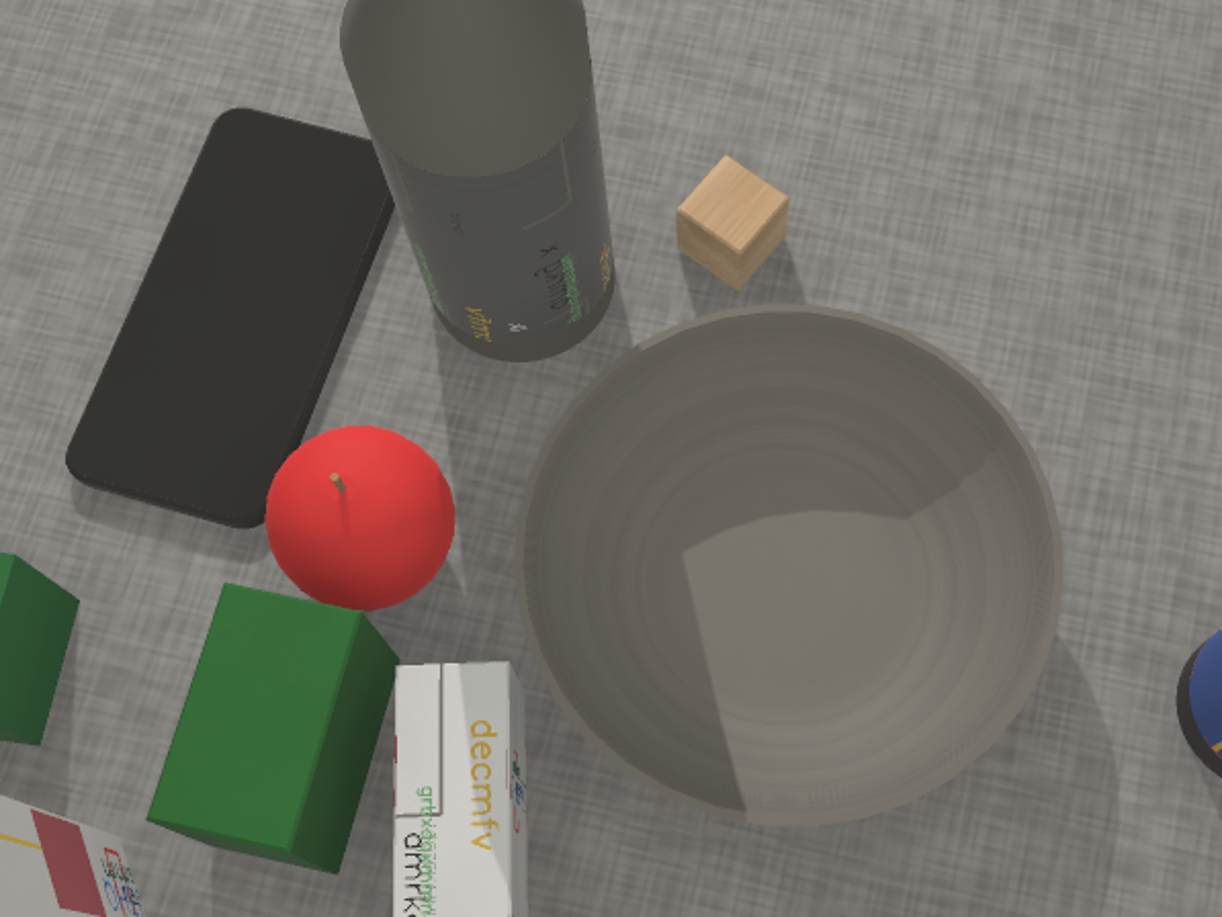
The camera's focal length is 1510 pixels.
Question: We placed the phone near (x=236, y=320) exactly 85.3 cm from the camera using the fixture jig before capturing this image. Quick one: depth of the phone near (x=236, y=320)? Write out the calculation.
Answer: Distance from the camera ≈ 85.3 cm (given)
Answer: 85.3 cm
